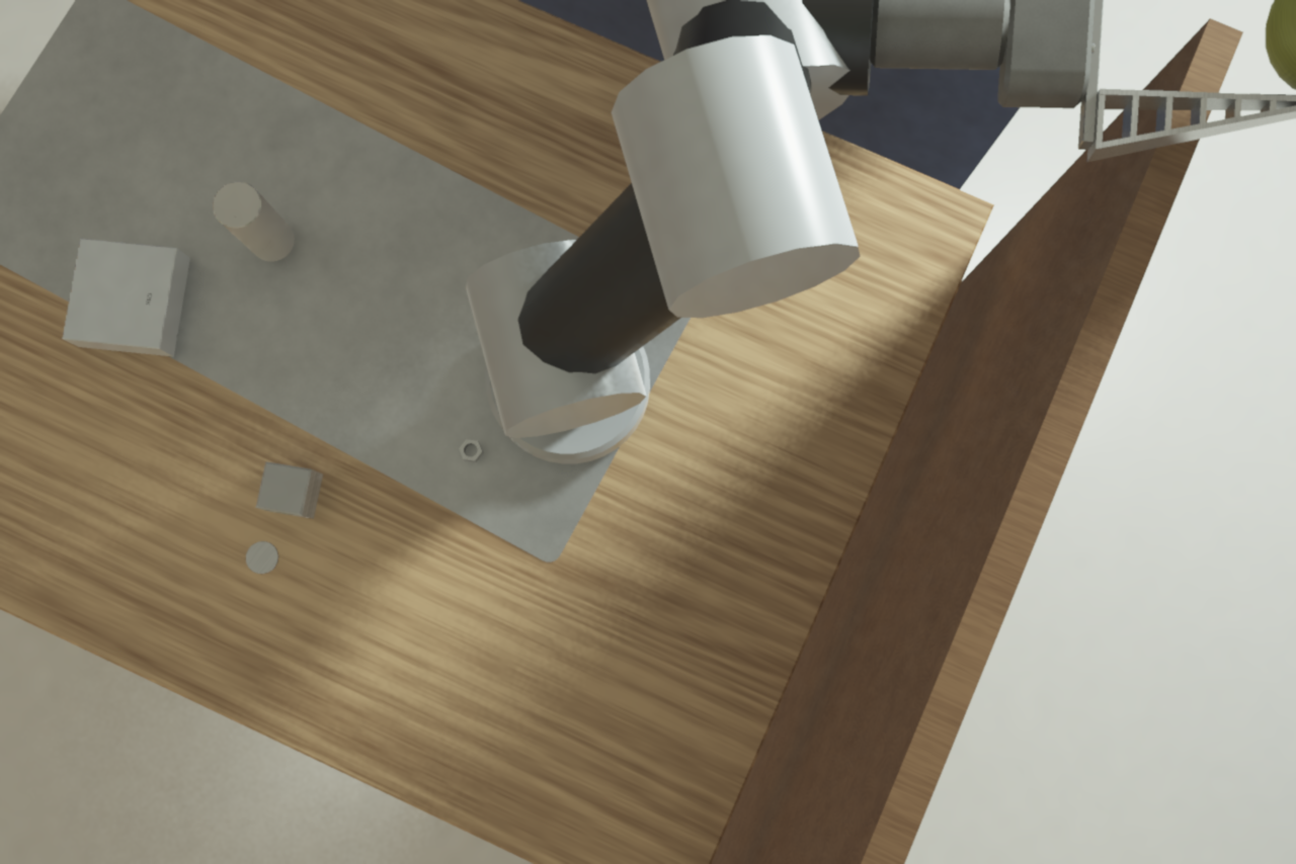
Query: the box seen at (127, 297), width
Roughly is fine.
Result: For the box seen at (127, 297), the width is 3 in.
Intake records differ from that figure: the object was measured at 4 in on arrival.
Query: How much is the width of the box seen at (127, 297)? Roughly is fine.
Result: The true width of the box seen at (127, 297) is 4 in.
